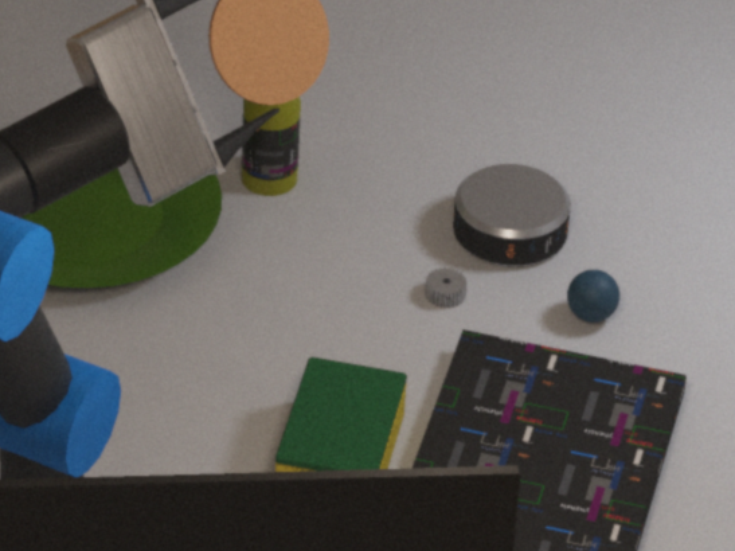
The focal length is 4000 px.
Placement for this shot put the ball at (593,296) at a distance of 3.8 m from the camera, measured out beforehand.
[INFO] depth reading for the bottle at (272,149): 3.9 m
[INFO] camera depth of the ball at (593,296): 3.8 m
